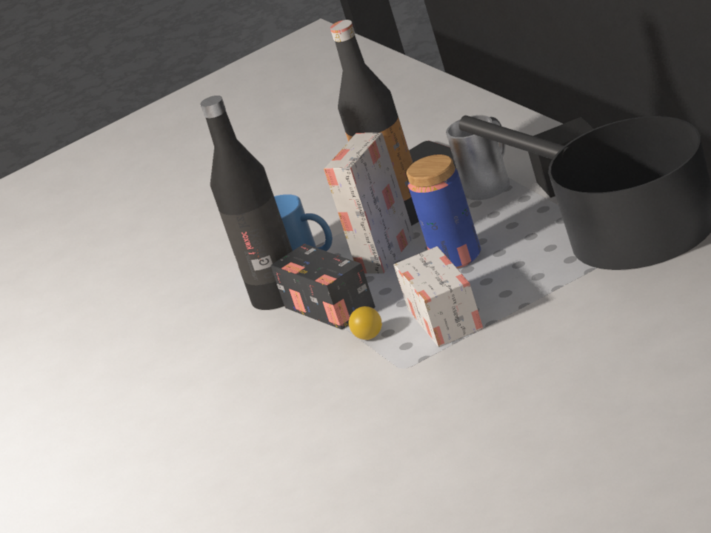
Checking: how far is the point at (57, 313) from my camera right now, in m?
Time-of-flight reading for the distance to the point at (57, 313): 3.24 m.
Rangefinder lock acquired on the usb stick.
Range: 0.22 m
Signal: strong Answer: 3.24 m
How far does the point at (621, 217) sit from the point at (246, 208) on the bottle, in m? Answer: 0.44 m
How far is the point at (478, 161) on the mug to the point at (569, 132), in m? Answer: 0.12 m
